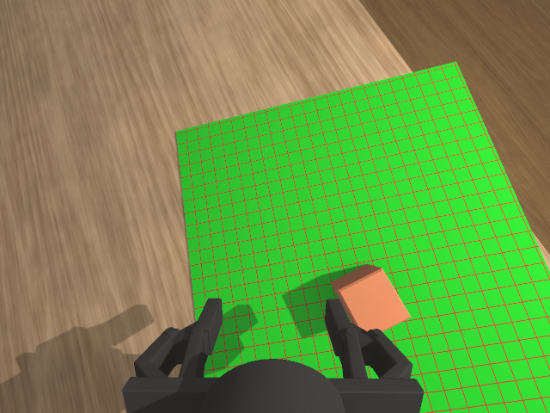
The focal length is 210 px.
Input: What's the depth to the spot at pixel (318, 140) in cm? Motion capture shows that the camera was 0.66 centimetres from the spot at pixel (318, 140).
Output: Roughly 23.4 centimetres. The 0.66 centimetres figure must have the wrong number or unit.
